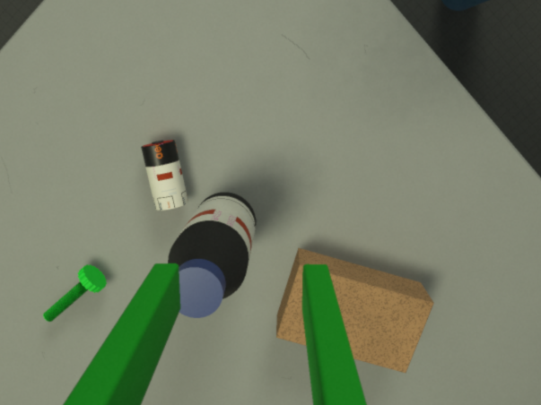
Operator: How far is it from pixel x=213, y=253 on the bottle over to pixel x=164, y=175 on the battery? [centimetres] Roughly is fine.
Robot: Roughly 11 cm.
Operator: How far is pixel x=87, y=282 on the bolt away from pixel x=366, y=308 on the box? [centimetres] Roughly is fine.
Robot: Roughly 22 cm.
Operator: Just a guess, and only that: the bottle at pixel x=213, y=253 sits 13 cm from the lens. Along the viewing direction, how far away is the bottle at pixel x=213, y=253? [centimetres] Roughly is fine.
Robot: Roughly 29 cm.
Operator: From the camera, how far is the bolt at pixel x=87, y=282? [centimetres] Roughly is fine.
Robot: Roughly 40 cm.
